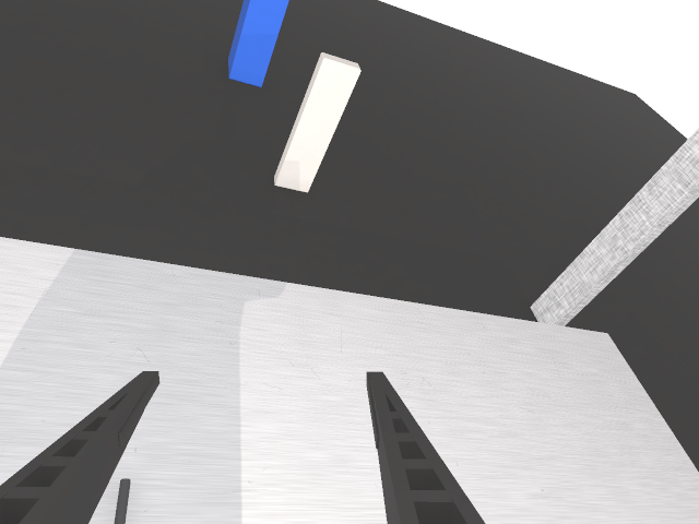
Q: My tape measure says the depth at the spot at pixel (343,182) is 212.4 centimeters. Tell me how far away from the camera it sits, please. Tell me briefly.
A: The stated value is 212.4 centimeters.
